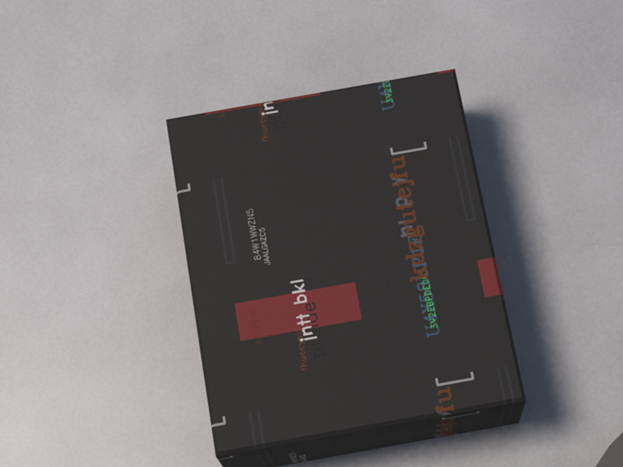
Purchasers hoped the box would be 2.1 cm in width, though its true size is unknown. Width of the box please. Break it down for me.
Distance ~ 34.7 cm
Endpoints: (192, 298), (492, 244)
Apparent size = sqrt((492 - 192)**2 + (298 - 244)**2) = 305 px
Focal length ~ 1530 px
Physical size = distance * apparent size / focal length = 34.7 * 305 / 1530 = 6.9 cm
